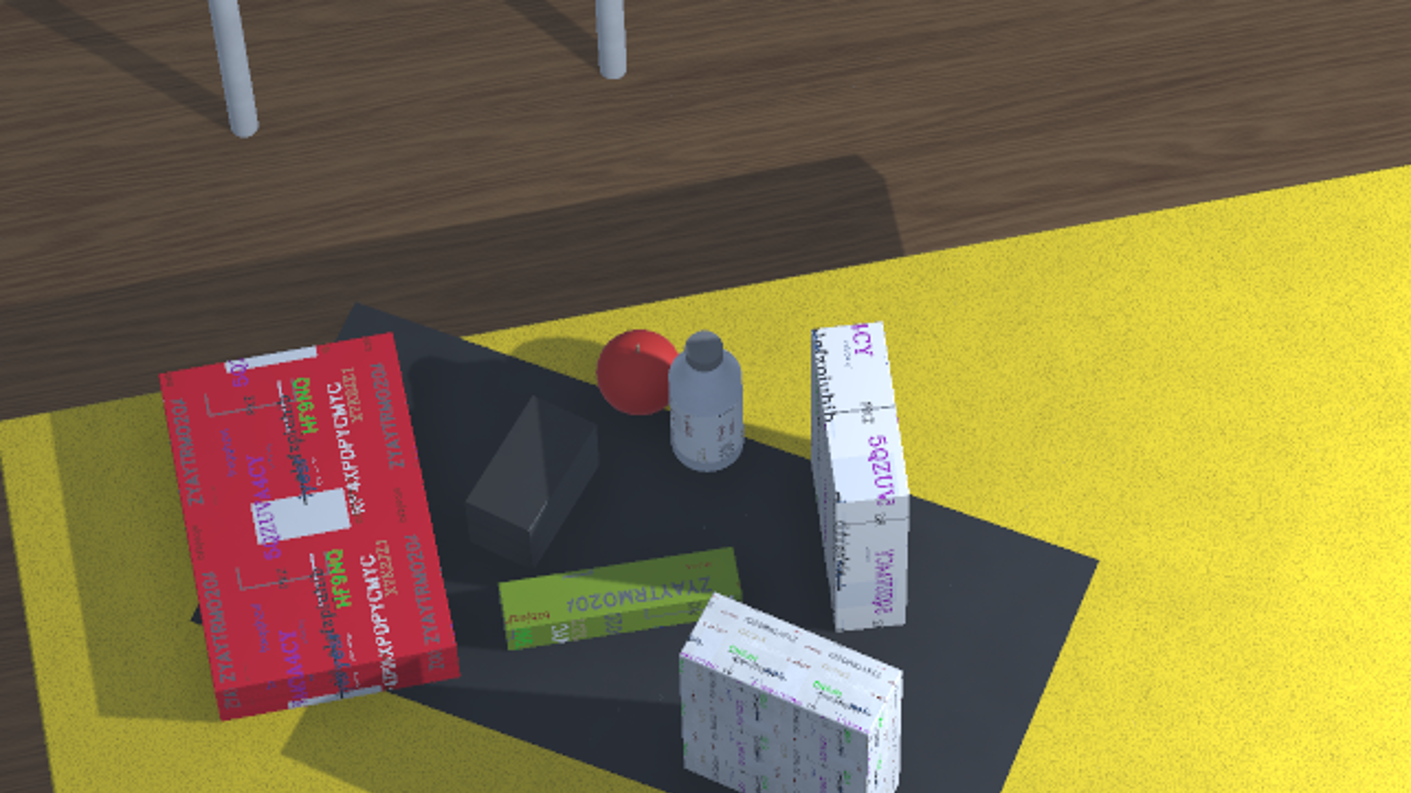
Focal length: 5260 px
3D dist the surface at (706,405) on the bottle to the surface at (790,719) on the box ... 0.32m
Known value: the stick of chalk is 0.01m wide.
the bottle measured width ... 0.06m
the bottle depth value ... 4.13m
